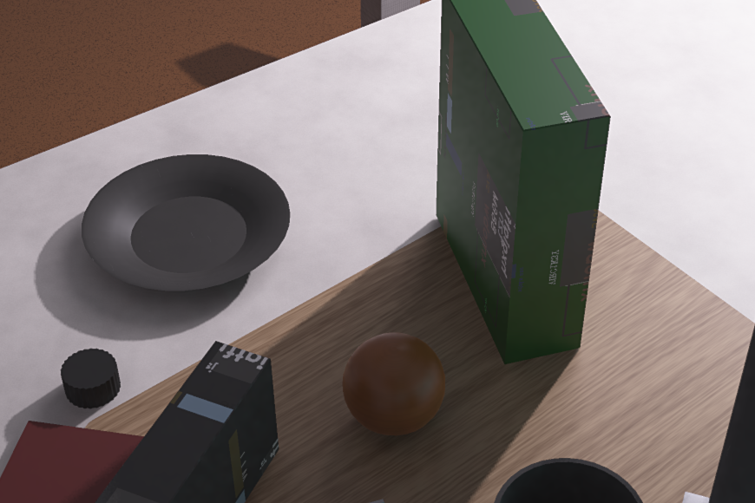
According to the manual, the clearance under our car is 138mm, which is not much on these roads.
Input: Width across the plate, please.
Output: 152mm.
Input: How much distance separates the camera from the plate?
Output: 1054mm.
